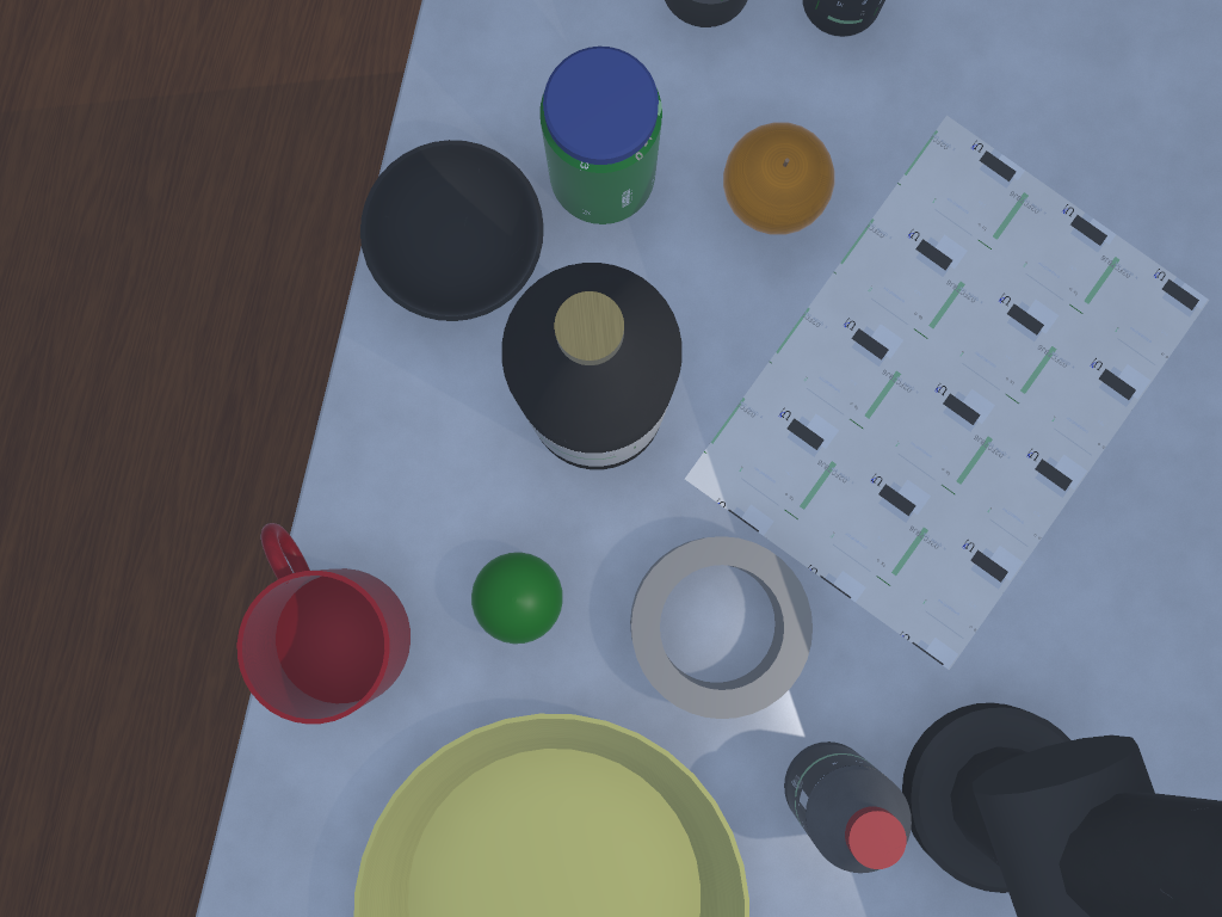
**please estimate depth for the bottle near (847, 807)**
29.6 in

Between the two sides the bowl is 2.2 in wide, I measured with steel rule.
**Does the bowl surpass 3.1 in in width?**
no

